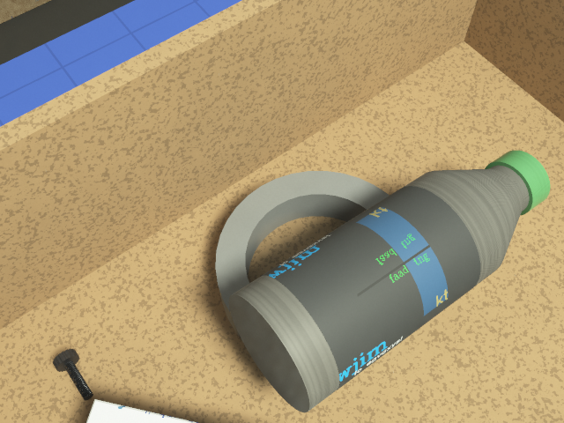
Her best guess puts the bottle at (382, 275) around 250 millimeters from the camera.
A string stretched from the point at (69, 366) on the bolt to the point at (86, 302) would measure 37 millimeters.
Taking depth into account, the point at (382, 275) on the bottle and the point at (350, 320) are 23 millimeters apart.
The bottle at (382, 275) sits 252 millimeters from the camera.
